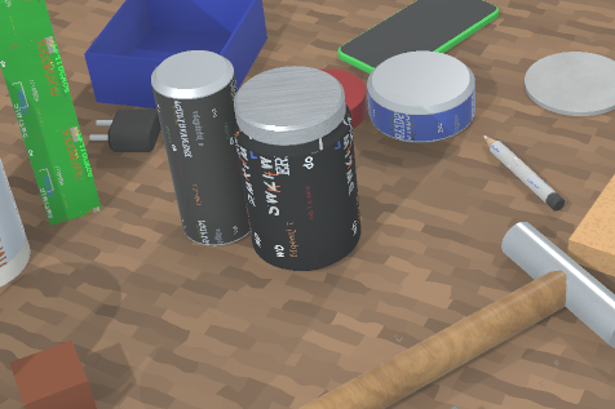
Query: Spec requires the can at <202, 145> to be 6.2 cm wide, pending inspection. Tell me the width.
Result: approximately 4.6 cm
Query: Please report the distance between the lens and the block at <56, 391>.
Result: approximately 68 cm
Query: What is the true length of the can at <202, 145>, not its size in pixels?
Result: approximately 13.8 cm
